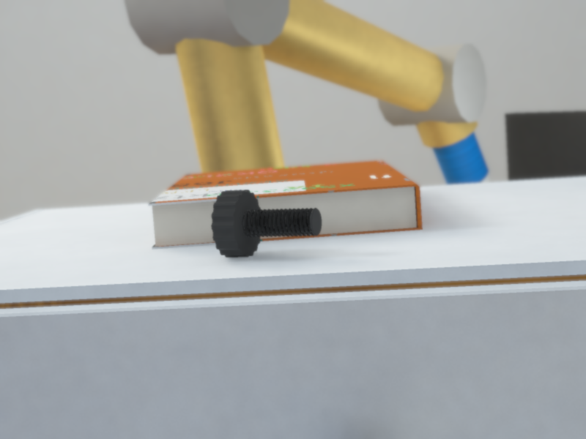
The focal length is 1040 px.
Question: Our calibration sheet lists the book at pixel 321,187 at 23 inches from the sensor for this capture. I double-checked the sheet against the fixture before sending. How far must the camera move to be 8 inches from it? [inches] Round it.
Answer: 15 inches

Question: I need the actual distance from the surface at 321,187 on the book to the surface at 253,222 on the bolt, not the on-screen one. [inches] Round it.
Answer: 3 inches

